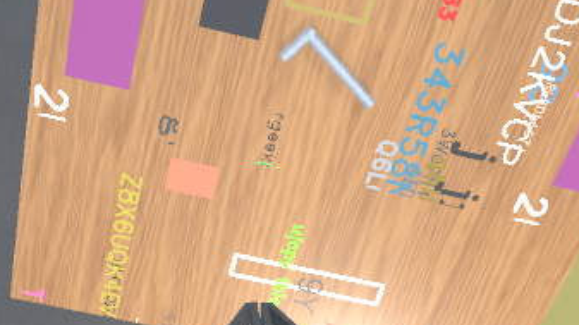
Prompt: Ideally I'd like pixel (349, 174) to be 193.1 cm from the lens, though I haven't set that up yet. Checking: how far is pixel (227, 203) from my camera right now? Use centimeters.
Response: 37.4

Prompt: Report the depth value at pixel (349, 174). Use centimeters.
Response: 37.8

